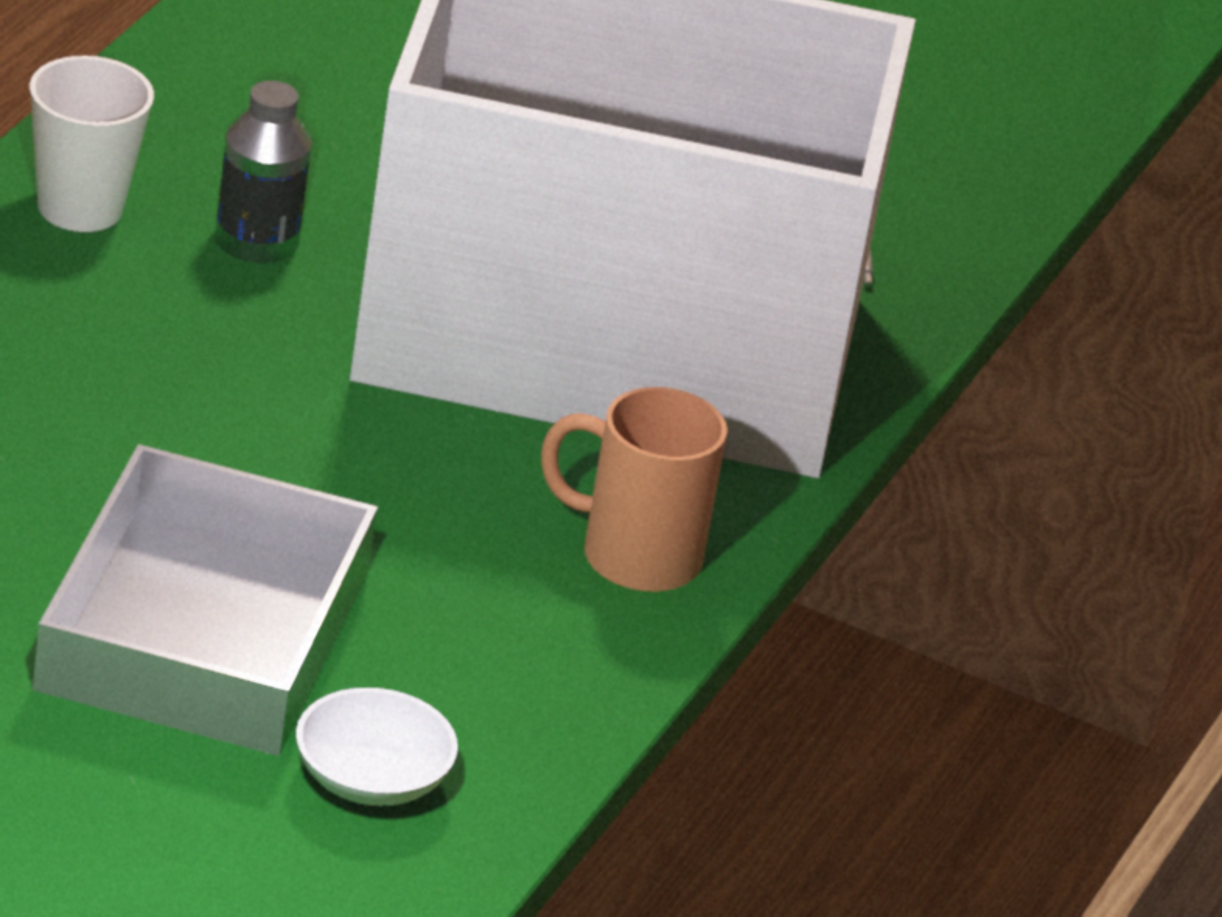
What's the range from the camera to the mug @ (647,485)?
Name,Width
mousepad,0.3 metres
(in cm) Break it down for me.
True size ≈ 11.1 cm
Edge pixels: (543, 468), (714, 499)
Size in the image = √((714 − 543)² + (499 − 468)²) = 174 px
Focal length ≈ 5830 px
Distance = focal length × true size ÷ size in the image = 5830 × 11.1 ÷ 174 = 371.9 cm
